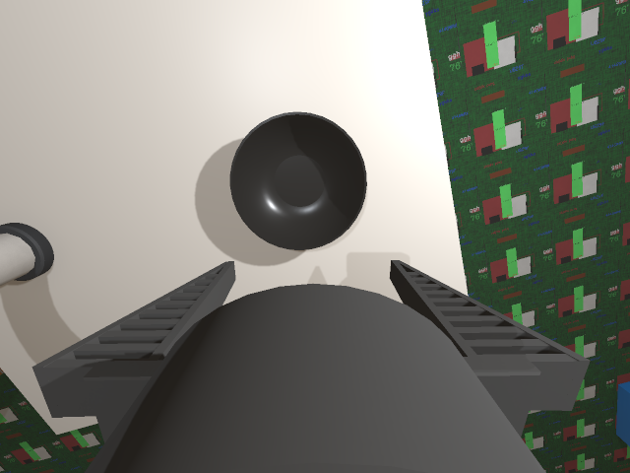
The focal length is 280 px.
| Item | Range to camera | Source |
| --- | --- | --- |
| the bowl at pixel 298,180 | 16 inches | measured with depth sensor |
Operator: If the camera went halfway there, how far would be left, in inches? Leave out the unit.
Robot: 8
